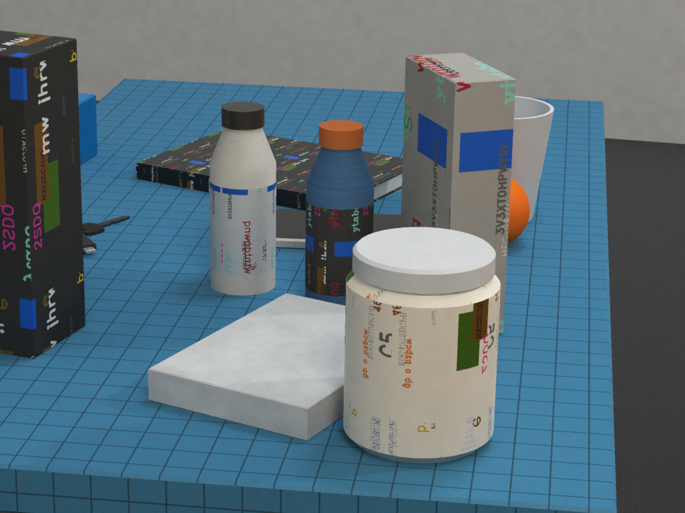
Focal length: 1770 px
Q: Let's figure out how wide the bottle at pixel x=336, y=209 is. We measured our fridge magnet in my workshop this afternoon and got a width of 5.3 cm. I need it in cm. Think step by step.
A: Distance ~ 119.8 cm
Endpoints: (306, 212), (373, 213)
Size in pixels = sqrt((373 - 306)**2 + (213 - 212)**2) = 67 px
Actual size = distance * size in pixels / focal length = 119.8 * 67 / 1770 = 4.5 cm
